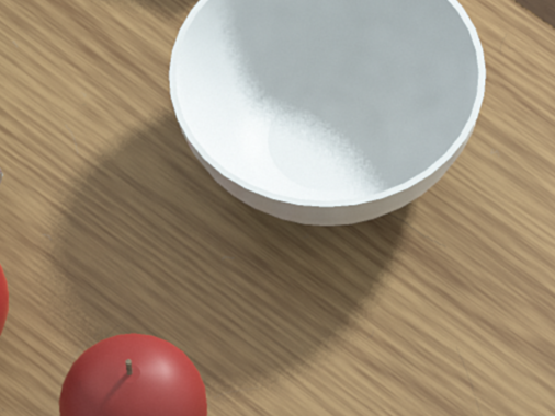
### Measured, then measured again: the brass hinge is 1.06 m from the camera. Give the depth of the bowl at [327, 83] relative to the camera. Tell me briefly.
It's about 1.84 m away.

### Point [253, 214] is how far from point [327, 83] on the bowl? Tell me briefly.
Around 0.08 m, point to point.

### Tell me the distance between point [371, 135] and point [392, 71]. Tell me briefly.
Approximately 0.03 m.

